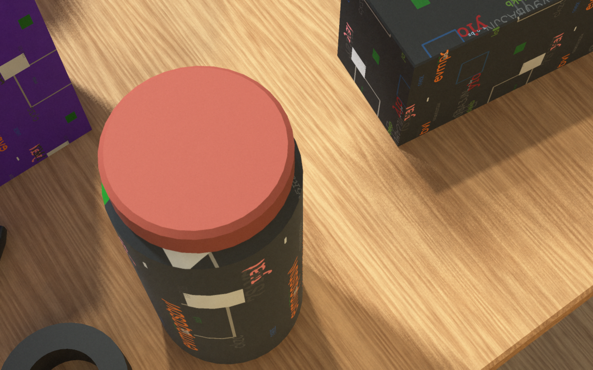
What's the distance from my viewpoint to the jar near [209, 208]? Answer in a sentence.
Measured from the camera, the jar near [209, 208] is 25.7 cm away.
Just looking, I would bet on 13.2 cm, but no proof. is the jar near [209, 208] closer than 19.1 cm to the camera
no
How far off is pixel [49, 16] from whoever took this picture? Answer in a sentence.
Along the camera's viewing axis, pixel [49, 16] is 46.4 cm out.
